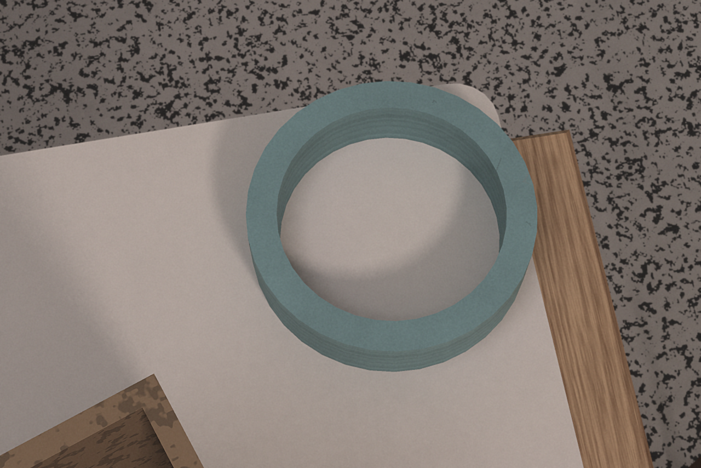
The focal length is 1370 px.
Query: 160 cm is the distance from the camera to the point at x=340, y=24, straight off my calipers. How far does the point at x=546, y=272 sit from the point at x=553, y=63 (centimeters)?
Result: About 112.8 cm.
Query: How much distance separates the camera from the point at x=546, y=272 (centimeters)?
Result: About 48.5 cm.
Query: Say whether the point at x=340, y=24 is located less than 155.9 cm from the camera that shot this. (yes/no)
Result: No.
